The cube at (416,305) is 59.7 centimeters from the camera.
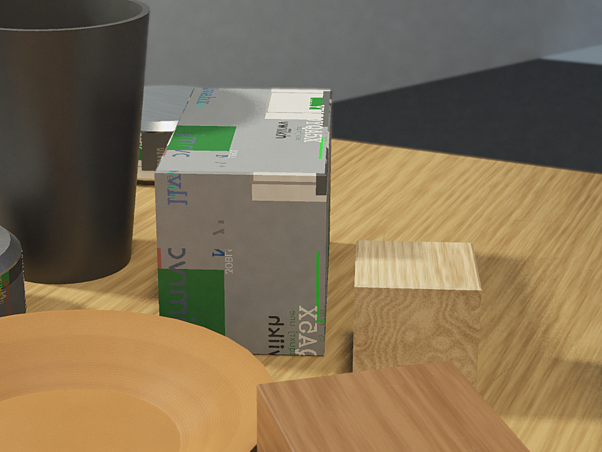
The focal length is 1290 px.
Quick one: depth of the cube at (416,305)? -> 59.7 centimeters.
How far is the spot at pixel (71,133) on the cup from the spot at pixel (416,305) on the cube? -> 22.5 centimeters.
